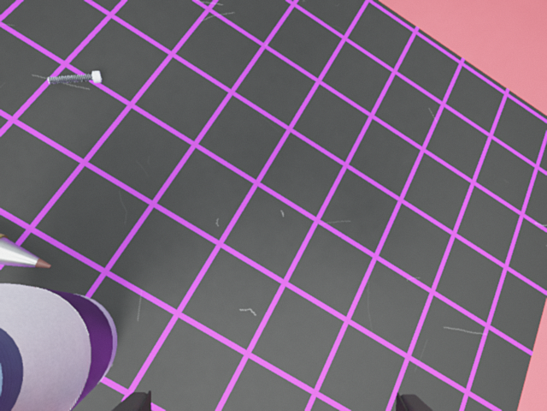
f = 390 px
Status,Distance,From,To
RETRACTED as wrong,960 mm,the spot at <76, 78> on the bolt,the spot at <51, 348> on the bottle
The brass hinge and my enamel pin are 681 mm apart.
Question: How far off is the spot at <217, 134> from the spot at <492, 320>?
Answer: approx. 206 mm

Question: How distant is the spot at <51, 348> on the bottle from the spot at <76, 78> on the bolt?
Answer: approx. 160 mm

